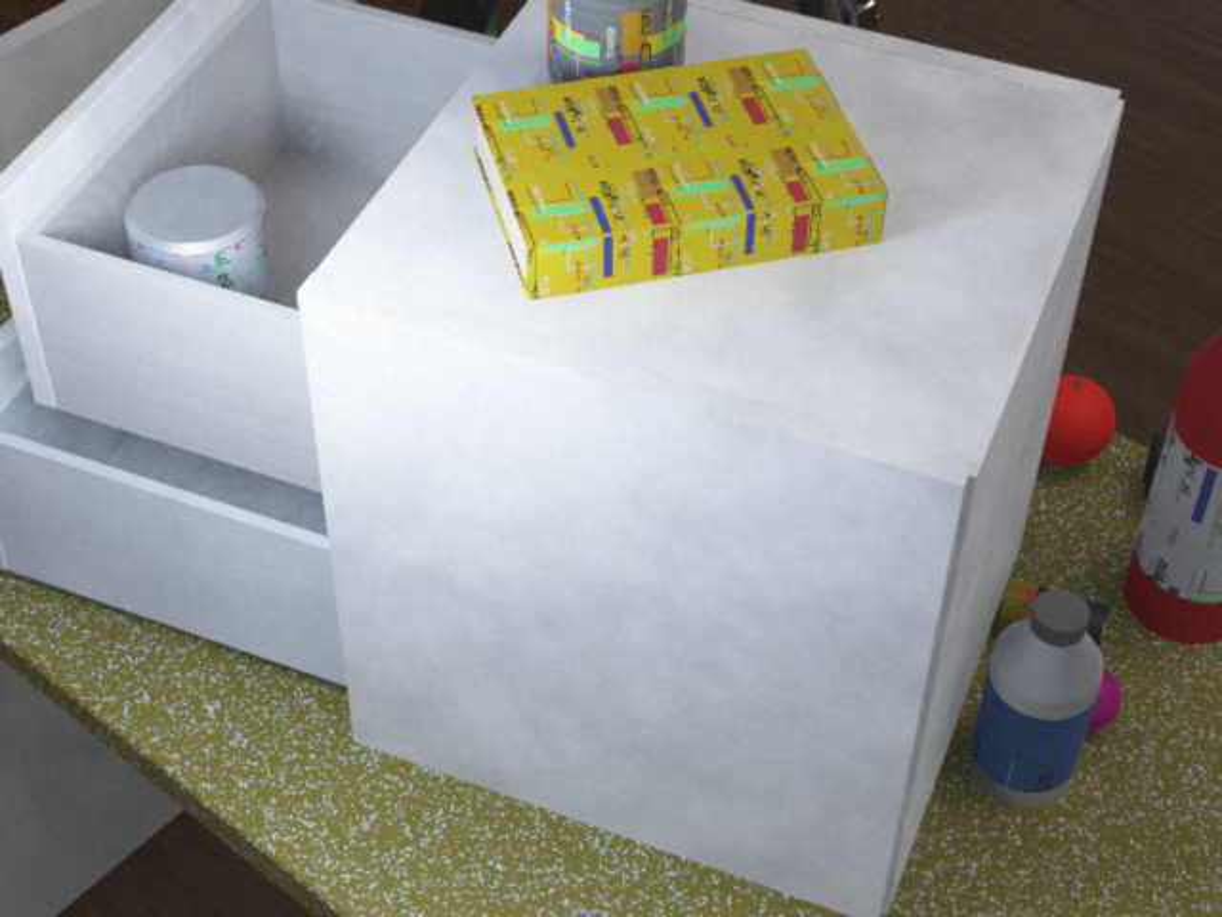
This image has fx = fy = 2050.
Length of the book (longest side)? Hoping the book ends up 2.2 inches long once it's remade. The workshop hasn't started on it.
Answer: About 7.1 inches.
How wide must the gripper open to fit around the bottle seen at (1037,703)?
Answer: About 2.3 inches.
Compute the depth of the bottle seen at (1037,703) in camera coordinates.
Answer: About 43.5 inches.
